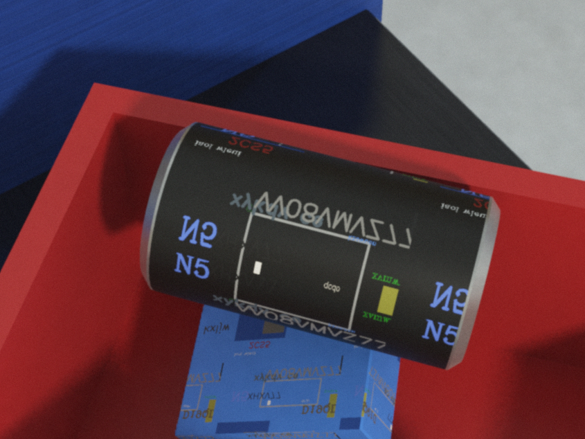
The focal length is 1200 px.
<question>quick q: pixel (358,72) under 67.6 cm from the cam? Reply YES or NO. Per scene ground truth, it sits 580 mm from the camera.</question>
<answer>YES</answer>
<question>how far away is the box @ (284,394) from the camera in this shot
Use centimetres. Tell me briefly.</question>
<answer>40.9 cm.</answer>
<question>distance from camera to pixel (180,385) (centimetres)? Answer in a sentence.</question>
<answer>It's 48 cm away.</answer>
